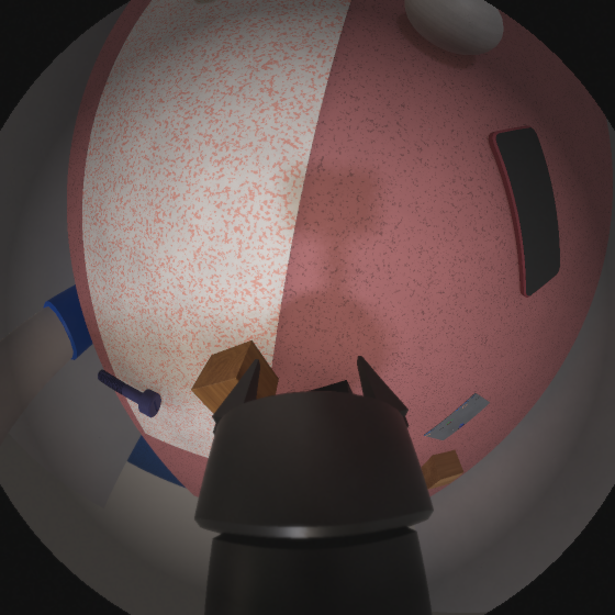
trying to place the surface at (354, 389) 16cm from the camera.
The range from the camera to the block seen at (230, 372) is 13cm.
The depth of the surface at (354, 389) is 18.2cm.
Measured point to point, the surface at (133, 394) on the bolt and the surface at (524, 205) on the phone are 41cm apart.
